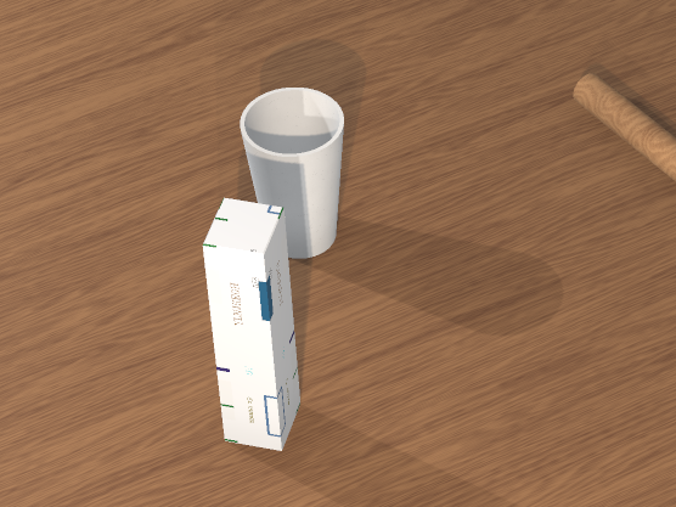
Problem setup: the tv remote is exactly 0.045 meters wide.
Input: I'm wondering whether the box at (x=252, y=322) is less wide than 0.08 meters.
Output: Yes
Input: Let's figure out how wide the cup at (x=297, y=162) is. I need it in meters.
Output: 0.06 meters
